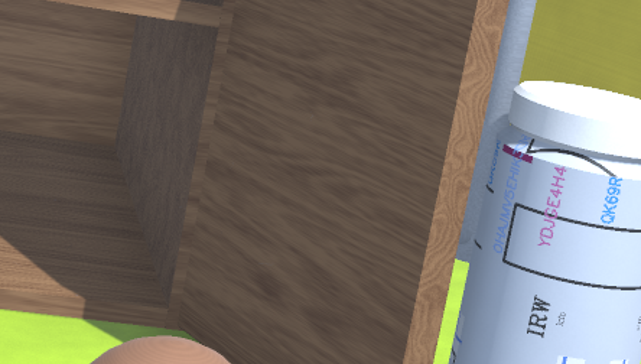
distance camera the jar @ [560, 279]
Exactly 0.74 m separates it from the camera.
0.74 m

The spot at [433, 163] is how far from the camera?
0.759 m

